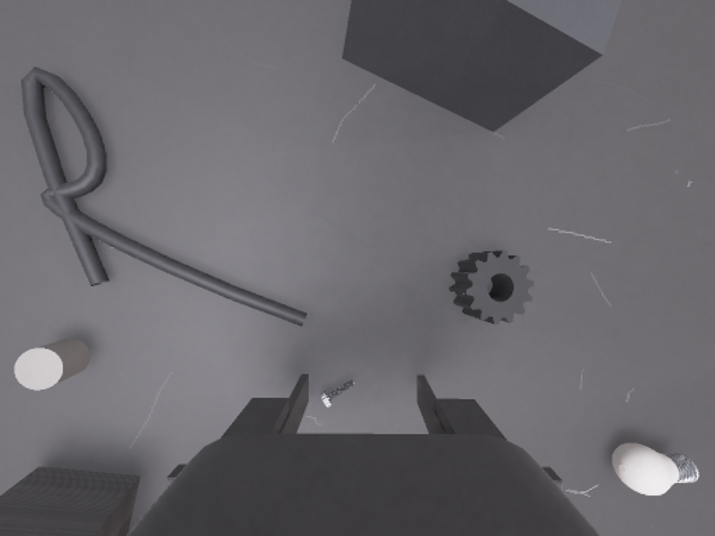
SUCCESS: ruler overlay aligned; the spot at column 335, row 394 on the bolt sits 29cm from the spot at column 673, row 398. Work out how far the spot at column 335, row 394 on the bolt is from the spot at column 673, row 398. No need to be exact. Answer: 29cm
